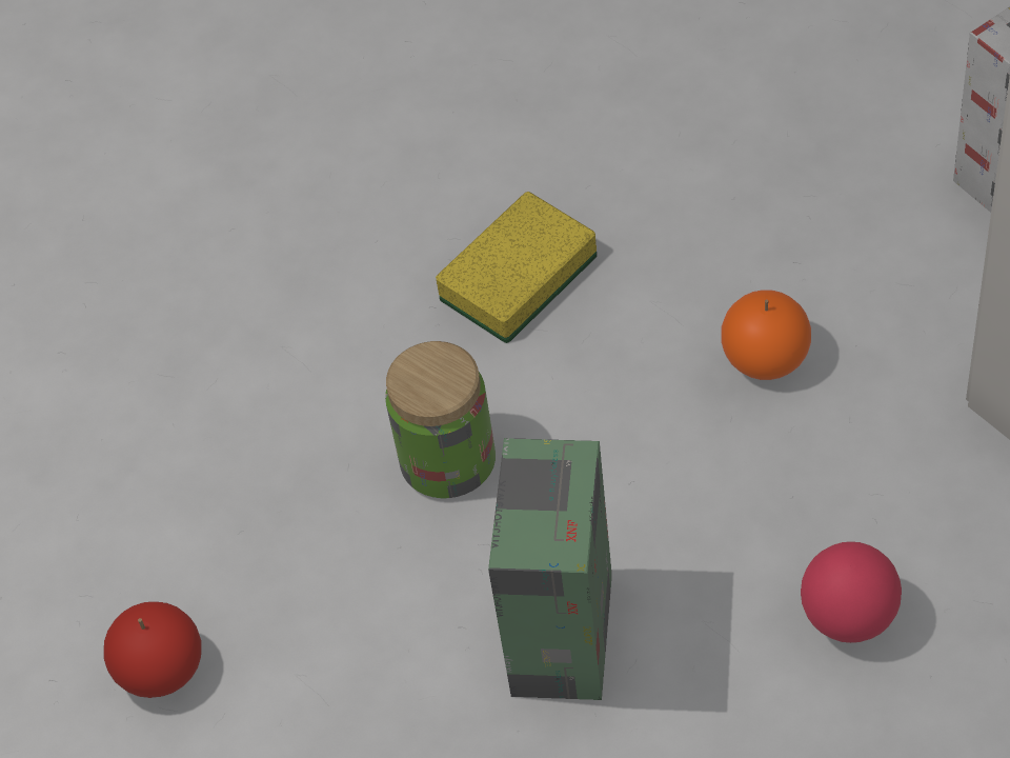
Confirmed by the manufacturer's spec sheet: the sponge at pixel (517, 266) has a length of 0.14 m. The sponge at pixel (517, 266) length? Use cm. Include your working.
Physical size ≈ 14.0 cm (your figure)
No estimate is needed, so the answer is 14.0 cm.
